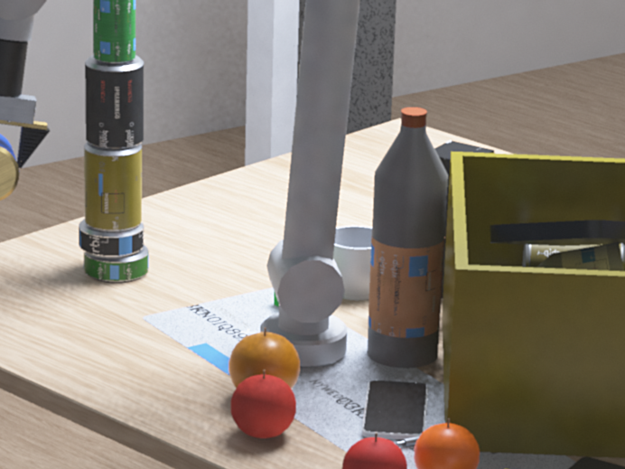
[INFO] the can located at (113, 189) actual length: 0.11 m
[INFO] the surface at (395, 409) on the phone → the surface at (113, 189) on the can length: 0.54 m
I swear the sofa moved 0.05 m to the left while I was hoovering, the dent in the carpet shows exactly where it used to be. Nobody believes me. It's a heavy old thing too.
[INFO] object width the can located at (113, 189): 0.07 m
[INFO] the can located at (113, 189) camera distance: 3.15 m
